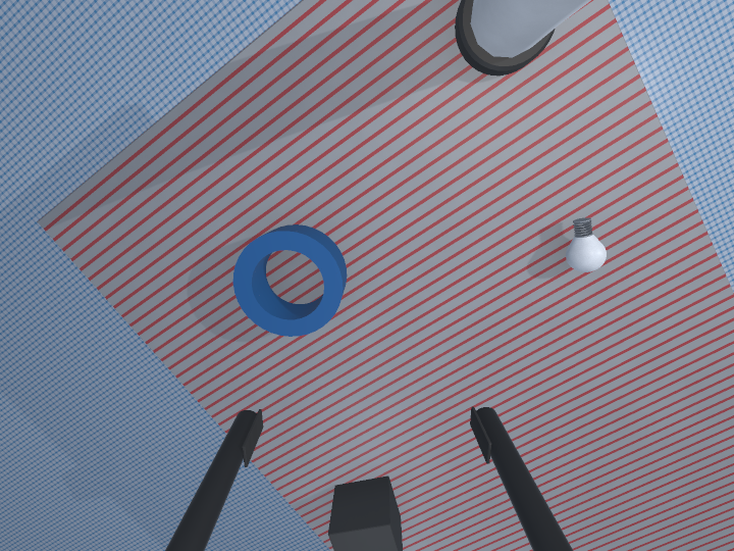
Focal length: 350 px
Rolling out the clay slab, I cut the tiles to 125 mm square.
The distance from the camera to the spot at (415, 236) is 398 mm.
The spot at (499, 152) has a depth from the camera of 371 mm.
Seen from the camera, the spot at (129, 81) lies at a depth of 973 mm.
